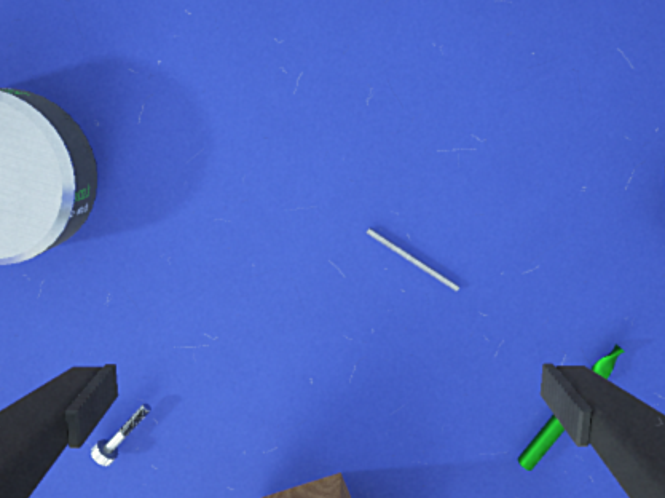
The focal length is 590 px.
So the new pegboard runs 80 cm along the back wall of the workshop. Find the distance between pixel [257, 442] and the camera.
34.8 cm

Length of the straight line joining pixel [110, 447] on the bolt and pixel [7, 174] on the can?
16.1 cm

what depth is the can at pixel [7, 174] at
27.9 cm

